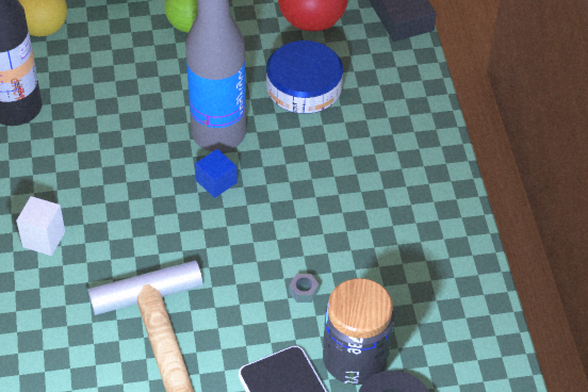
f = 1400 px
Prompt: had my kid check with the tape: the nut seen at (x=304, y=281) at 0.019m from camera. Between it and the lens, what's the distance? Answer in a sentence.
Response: 0.019m can't be right. It looks like about 1.4m.

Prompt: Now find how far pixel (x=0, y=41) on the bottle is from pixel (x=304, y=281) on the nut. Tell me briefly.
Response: Looks like 0.39m.

